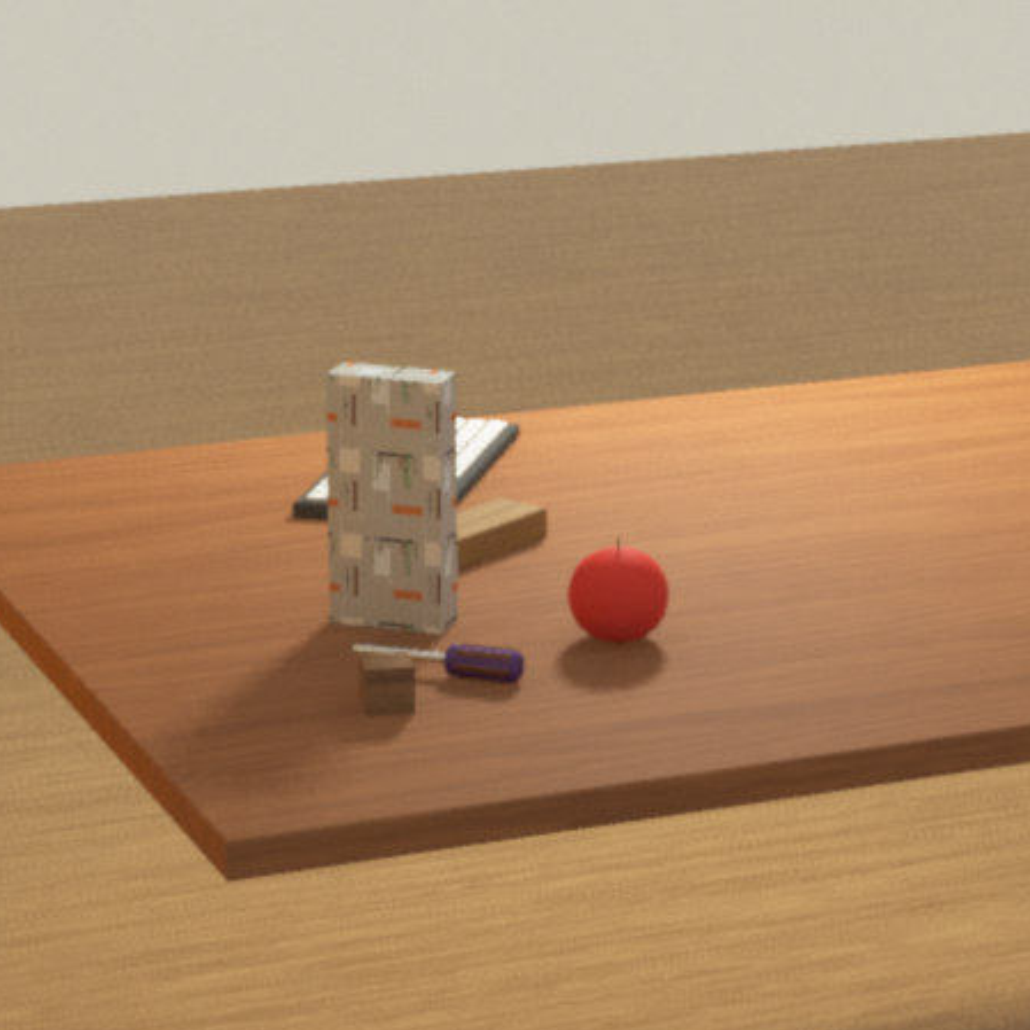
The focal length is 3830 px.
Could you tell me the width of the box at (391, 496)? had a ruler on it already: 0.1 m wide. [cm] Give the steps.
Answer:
Physical size: about 10.0 cm, as given
There's nothing to calculate: the width is 10.0 cm.
